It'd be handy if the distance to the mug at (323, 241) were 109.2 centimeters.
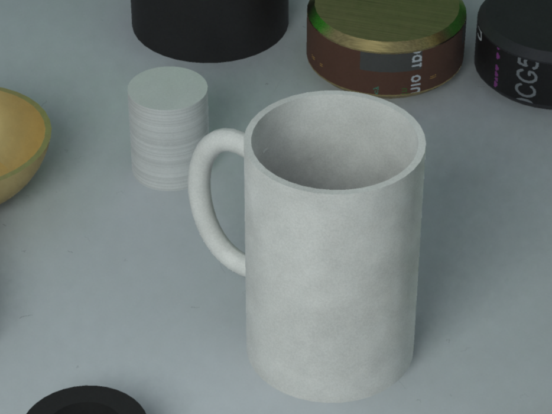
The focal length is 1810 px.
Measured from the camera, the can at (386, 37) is 93.8 centimeters away.
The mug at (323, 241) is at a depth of 71.7 centimeters.
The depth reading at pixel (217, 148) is 76.6 centimeters.
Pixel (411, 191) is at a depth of 72.2 centimeters.
